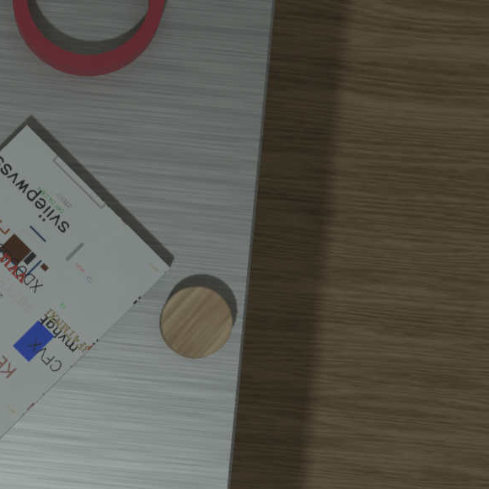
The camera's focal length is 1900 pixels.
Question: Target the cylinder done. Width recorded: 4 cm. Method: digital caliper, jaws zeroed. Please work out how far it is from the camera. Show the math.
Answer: Real size = 4.0 cm (your figure)
Opposite edges: (170, 348), (221, 297)
Apparent size = √((221 − 170)² + (348 − 297)²) = 72 px
Depth = focal length × real size ÷ apparent size = 1900 × 4.0 ÷ 72 = 105.6 cm
